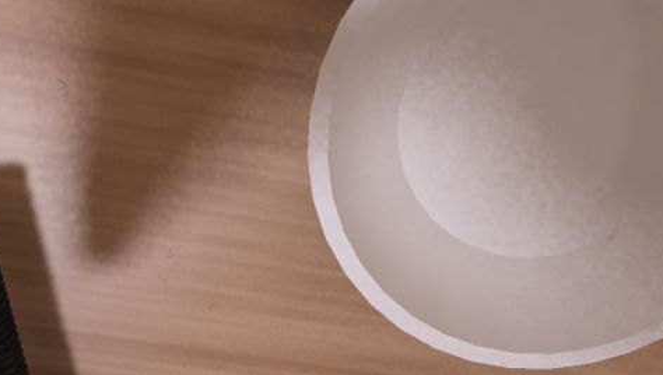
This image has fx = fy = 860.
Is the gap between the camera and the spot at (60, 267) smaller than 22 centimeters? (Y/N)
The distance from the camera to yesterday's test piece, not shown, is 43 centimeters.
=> Y
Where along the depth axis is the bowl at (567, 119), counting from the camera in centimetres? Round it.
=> 14
